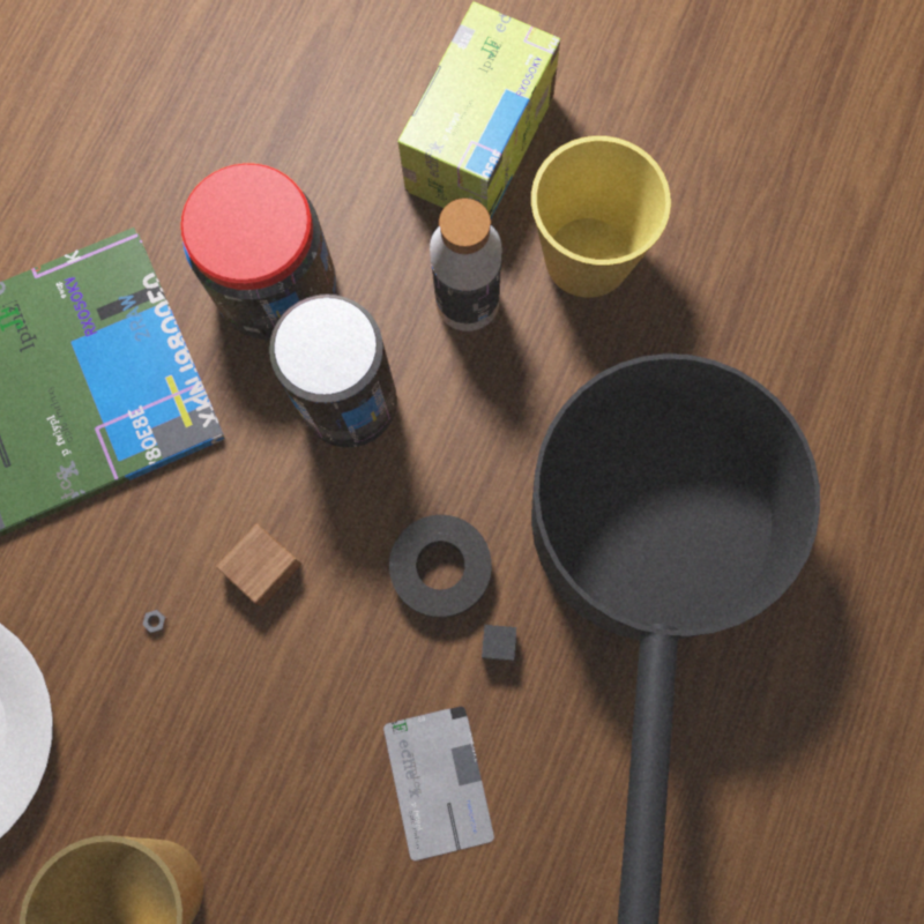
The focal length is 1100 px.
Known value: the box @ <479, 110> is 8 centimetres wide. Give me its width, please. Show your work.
Physical size = 8.0 cm (your figure)
Answer: 8.0 cm
